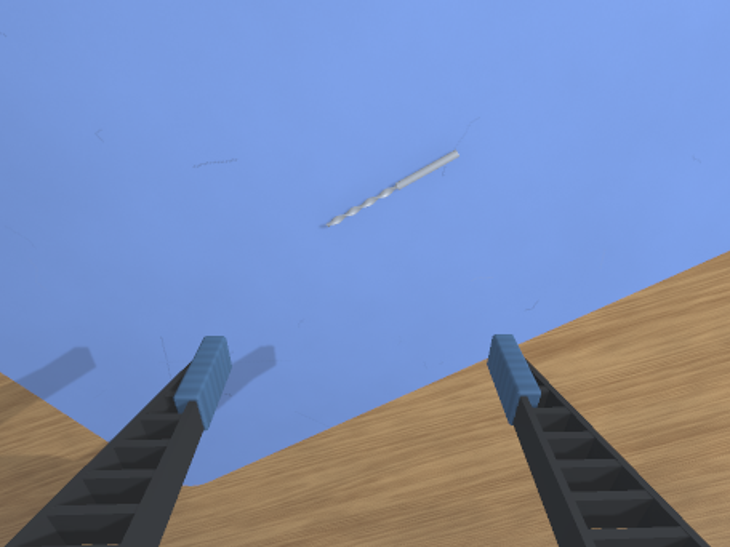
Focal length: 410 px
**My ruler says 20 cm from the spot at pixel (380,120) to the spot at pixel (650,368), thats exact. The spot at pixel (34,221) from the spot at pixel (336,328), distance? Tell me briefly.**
It comes to 13.3 cm.

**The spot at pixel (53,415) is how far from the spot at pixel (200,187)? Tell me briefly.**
Straight line: 16.6 cm.

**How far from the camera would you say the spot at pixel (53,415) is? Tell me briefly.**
It's 23.2 cm away.

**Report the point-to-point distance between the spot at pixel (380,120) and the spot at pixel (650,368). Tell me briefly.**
It comes to 20 cm.

